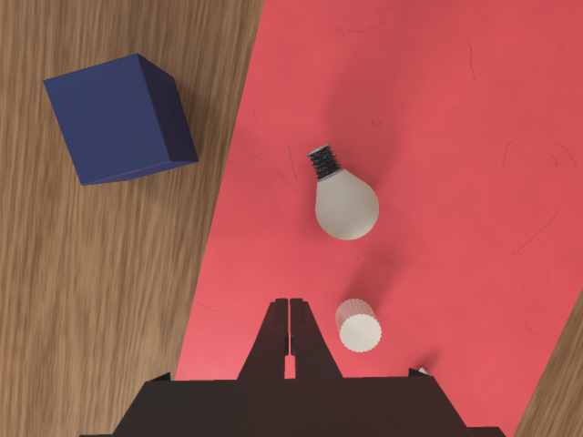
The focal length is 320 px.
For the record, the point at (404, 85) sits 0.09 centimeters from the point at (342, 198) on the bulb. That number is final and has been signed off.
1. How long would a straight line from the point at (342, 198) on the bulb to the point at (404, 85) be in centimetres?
Roughly 6.8 centimeters. The 0.09 centimeters figure must have the wrong number or unit.
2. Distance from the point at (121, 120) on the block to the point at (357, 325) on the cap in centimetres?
14 centimeters
